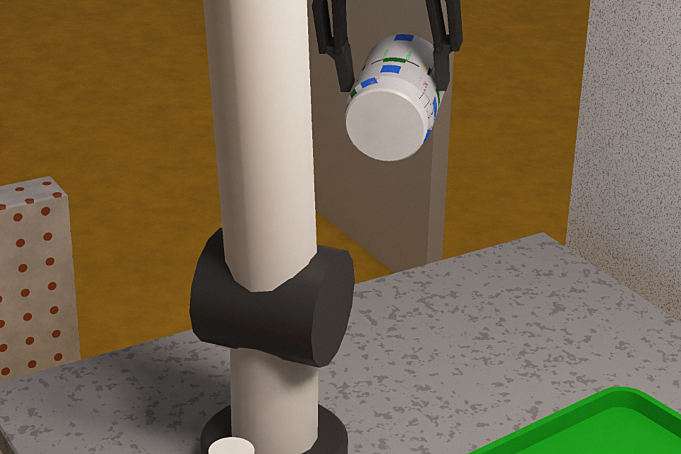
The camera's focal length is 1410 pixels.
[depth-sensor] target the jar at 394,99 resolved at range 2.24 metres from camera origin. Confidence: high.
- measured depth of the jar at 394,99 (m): 2.24
